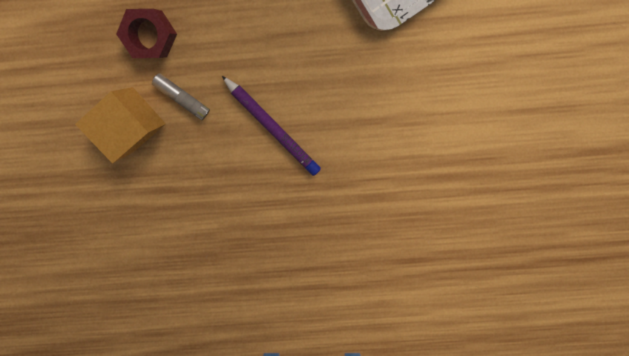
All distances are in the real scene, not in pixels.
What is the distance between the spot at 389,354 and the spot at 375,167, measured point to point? 17.4 centimeters.
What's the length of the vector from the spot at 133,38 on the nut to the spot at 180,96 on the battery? 5 centimeters.
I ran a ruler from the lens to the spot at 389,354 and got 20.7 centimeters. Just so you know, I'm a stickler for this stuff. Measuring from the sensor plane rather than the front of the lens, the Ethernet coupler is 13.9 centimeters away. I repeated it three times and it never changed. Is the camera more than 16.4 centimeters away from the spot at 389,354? Yes.
